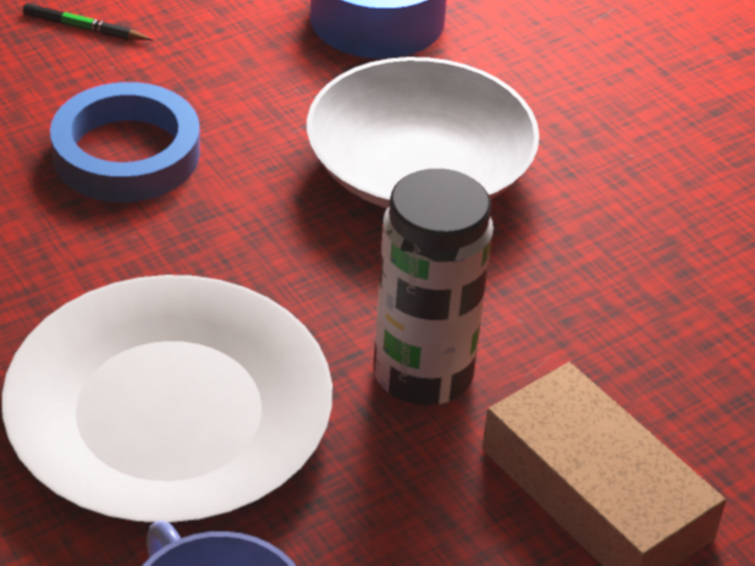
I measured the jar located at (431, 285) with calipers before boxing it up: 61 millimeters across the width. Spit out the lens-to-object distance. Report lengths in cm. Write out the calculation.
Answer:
Real size ~ 6.1 cm, as given
Edges: (379, 282), (483, 290)
Size in the image = sqrt((483 - 379)**2 + (290 - 282)**2) = 104 px
Focal length ~ 1750 px
Distance = focal length * real size / size in the image = 1750 * 6.1 / 104 = 102.6 cm
